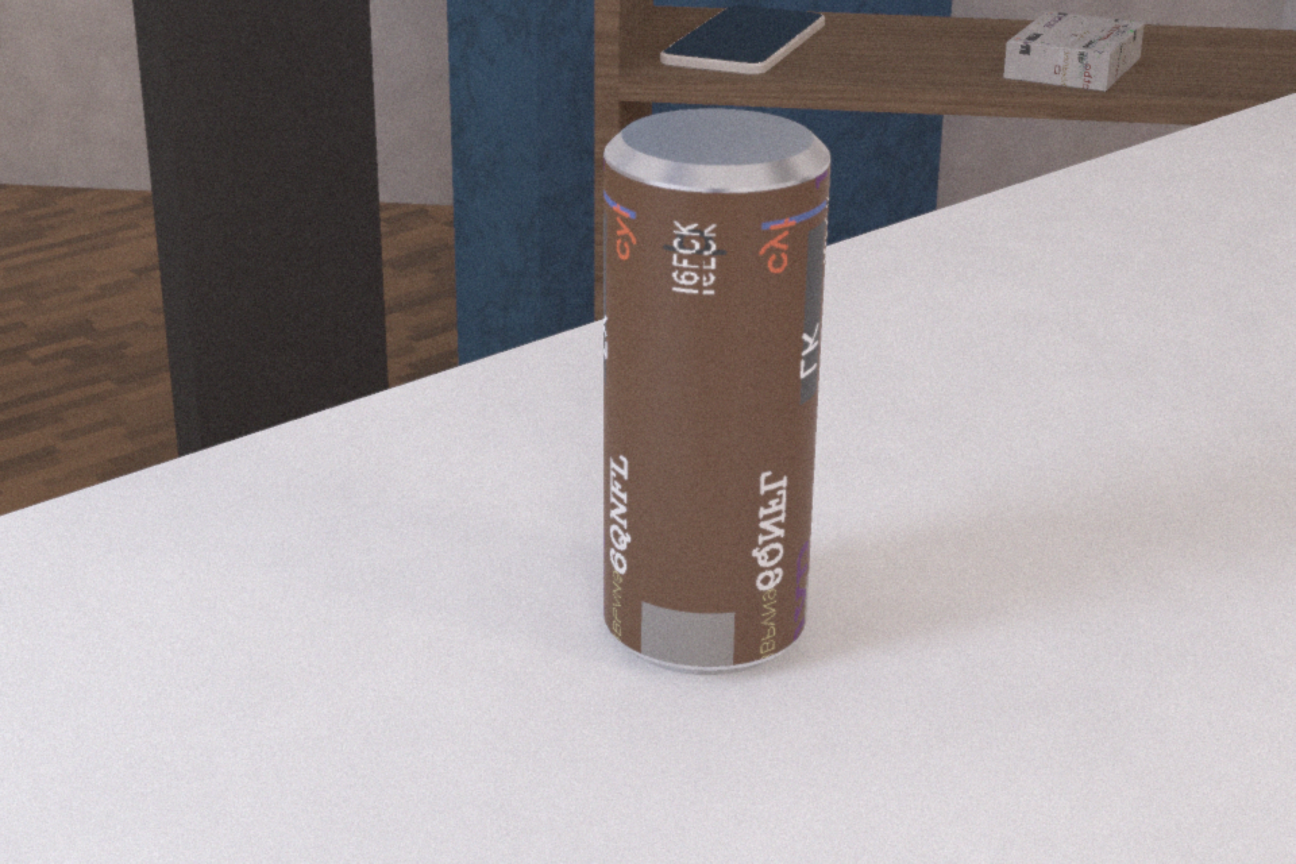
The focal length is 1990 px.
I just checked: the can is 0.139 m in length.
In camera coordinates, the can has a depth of 0.464 m.
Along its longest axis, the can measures 0.139 m.
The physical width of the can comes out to 0.051 m.
